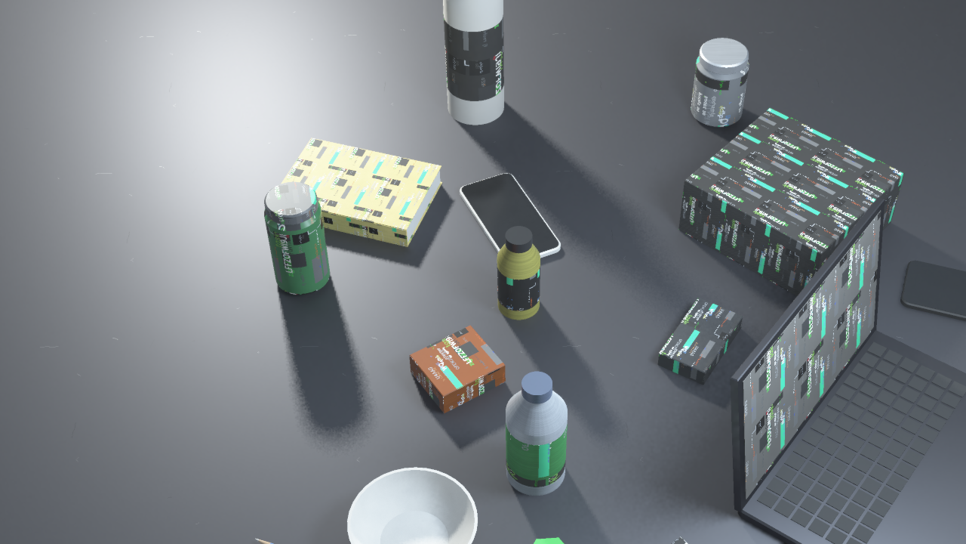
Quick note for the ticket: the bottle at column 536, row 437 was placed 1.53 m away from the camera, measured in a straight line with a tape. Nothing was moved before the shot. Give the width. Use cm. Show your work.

Depth ≈ 153.0 cm (from the question)
Endpoints: (506, 433), (566, 433)
Size in pixels = 566 - 506 = 60 px
Focal length ≈ 1360 px
Actual size = depth · size in pixels / focal length = 153.0 · 60 / 1360 = 6.8 cm
